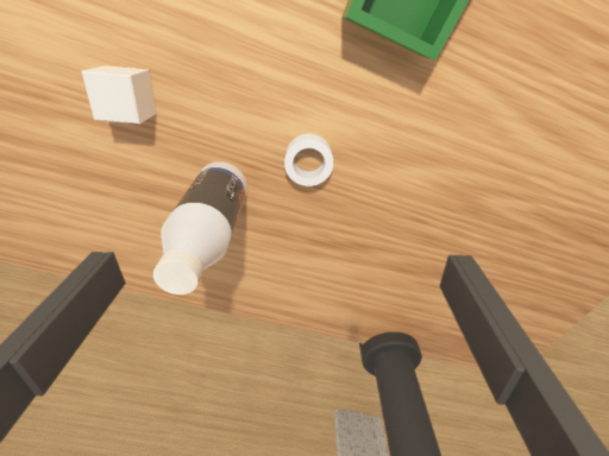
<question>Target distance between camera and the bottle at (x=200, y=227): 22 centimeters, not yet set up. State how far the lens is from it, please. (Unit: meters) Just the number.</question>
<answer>0.241</answer>
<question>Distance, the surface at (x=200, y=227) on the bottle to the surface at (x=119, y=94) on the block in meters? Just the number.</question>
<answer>0.133</answer>
